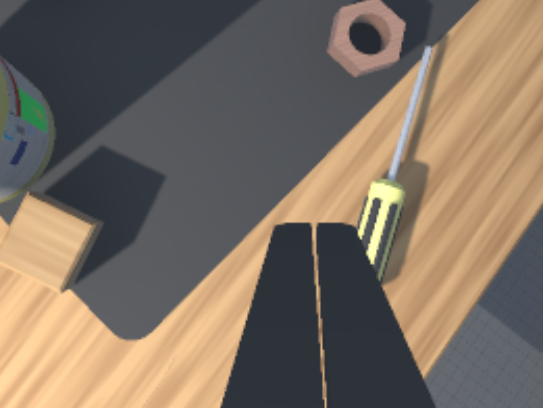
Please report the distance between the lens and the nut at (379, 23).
14 inches.

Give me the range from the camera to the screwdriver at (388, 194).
14 inches.

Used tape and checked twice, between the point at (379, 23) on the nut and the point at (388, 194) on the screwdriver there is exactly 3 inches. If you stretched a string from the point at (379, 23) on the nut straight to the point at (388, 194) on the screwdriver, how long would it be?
3 inches.

